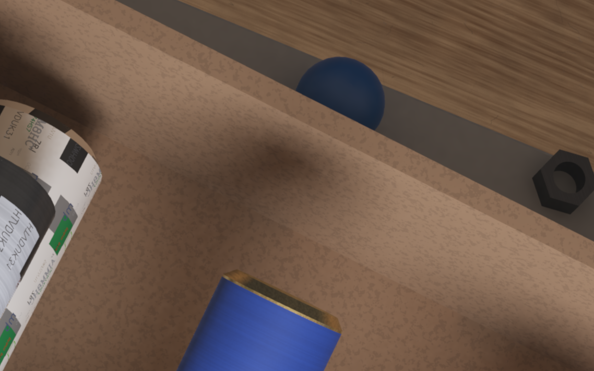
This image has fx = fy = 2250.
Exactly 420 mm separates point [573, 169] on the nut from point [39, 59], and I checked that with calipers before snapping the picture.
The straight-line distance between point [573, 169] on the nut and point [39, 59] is 420 mm.
